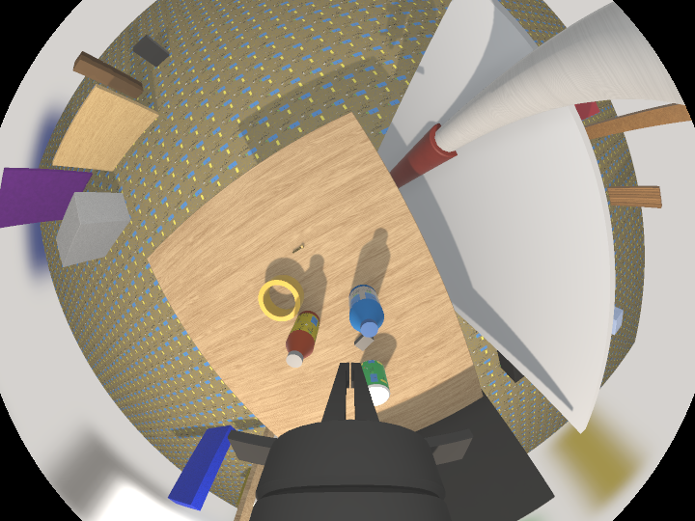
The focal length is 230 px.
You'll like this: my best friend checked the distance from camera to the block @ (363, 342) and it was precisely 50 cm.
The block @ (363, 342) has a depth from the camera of 50 cm.
